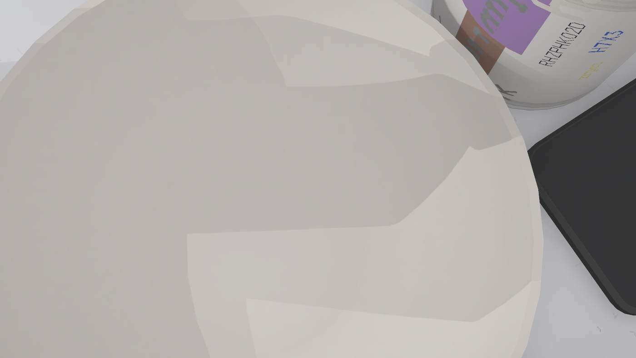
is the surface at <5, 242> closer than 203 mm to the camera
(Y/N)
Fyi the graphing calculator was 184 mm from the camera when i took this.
N
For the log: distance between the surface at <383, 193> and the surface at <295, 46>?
61 mm
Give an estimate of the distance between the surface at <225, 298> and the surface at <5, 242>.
76 mm
